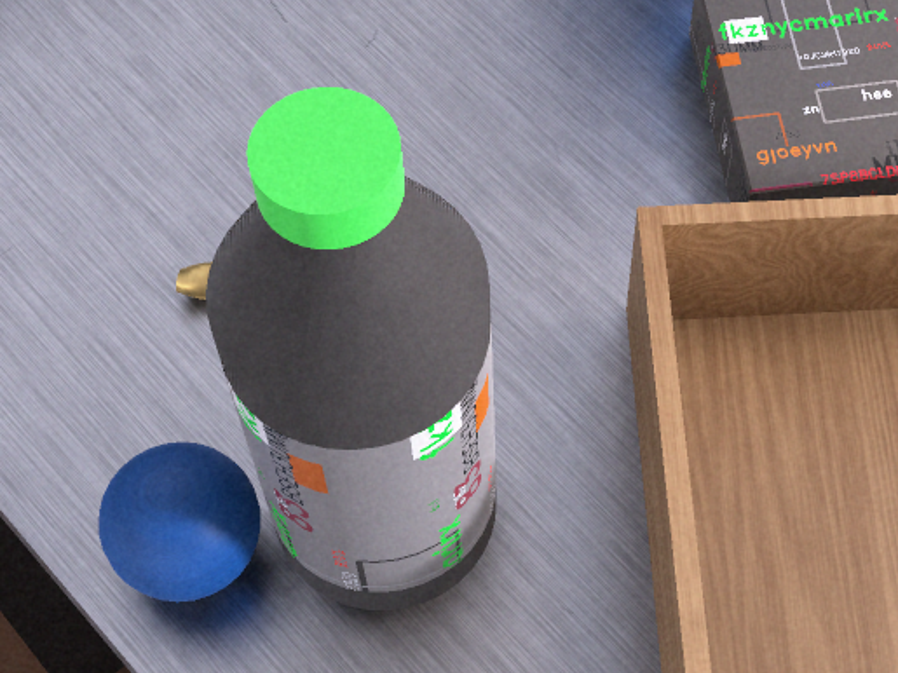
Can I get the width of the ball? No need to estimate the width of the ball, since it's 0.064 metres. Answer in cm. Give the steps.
Physical span = 6.4 cm (your figure)
So the width is 6.4 cm.
